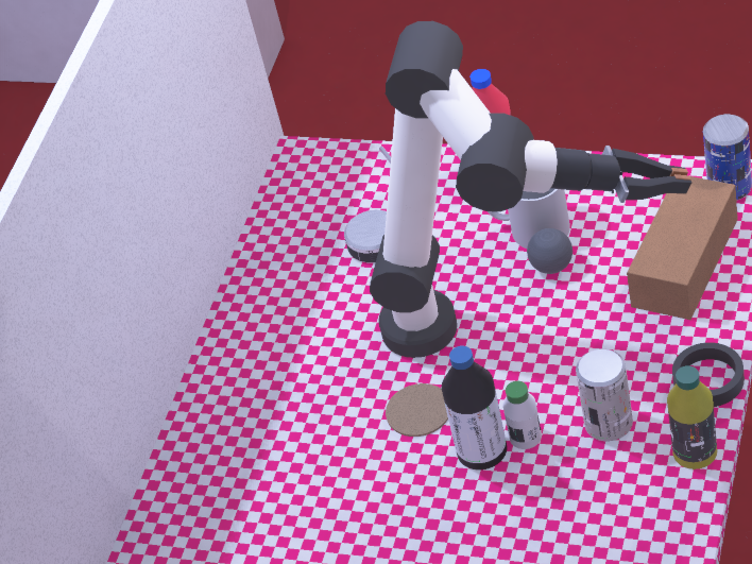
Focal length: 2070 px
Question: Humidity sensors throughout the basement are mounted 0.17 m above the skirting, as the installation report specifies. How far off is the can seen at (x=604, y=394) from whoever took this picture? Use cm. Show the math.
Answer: Real size: about 6.5 cm
Endpoints: (580, 399), (628, 391)
Apparent size = sqrt((628 - 580)^2 + (399 - 391)^2) = 49 px
Depth = focal length * real size / apparent size = 2070 * 6.5 / 49 = 274.6 cm
